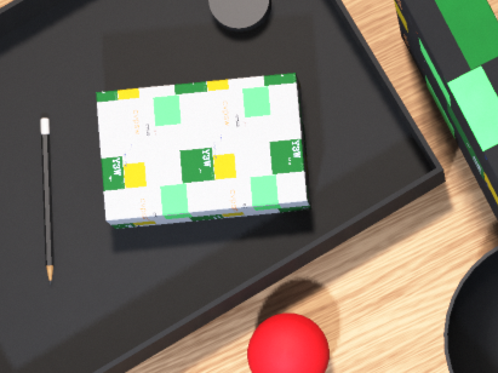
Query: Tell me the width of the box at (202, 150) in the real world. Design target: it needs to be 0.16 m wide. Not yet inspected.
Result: Roughly 0.11 m.
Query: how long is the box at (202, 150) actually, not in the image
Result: Roughly 0.16 m.
